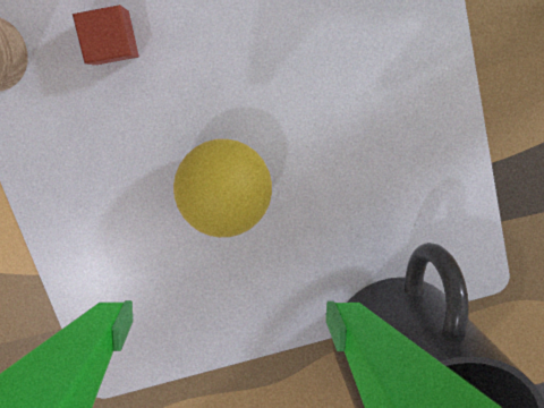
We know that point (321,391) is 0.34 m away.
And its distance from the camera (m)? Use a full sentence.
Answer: The distance from the camera to point (321,391) is 0.34 m.
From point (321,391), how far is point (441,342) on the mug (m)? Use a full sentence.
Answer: A string stretched from point (441,342) on the mug to point (321,391) would measure 0.124 m.
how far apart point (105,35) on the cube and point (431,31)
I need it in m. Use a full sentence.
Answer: The distance from point (105,35) on the cube to point (431,31) is 0.181 m.
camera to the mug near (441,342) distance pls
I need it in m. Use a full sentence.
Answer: The camera is separated from the mug near (441,342) by 0.244 m.
